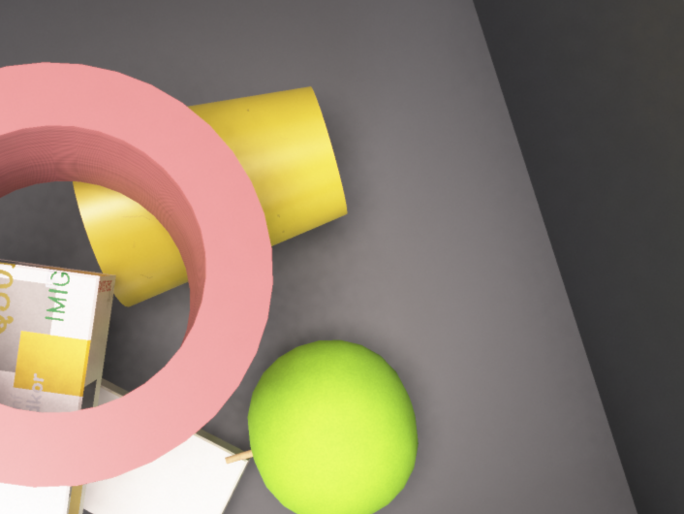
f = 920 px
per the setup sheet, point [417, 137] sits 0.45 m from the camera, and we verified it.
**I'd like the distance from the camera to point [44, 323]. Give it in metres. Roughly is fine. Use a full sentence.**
Point [44, 323] sits 0.33 m from the camera.

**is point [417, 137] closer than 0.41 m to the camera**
no

